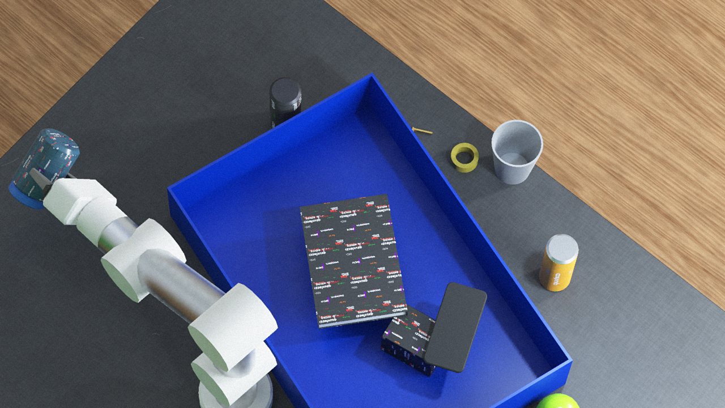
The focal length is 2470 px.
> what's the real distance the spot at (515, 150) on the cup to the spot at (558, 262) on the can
0.28 m.
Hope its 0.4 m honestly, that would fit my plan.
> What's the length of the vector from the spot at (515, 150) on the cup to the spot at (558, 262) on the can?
0.28 m.
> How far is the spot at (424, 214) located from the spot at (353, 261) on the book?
0.19 m.
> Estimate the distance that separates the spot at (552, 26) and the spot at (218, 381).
1.7 m.
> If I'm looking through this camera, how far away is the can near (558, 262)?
4.02 m.
